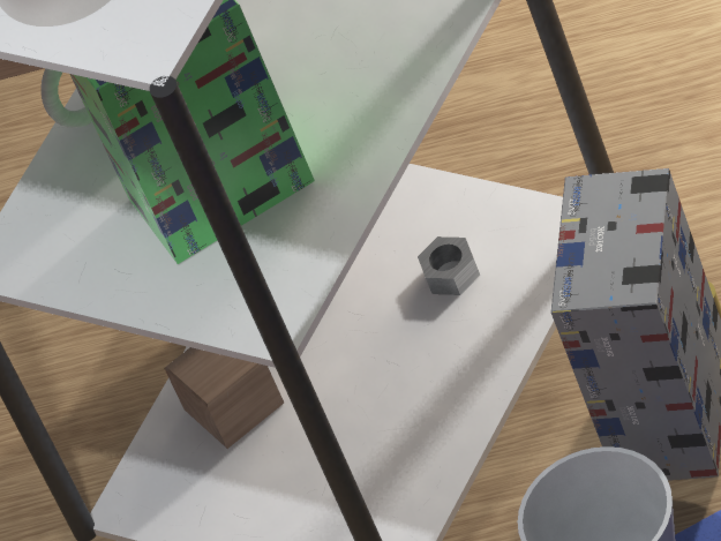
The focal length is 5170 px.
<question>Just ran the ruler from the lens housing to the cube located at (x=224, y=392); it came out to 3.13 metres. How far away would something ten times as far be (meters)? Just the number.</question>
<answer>31.3</answer>
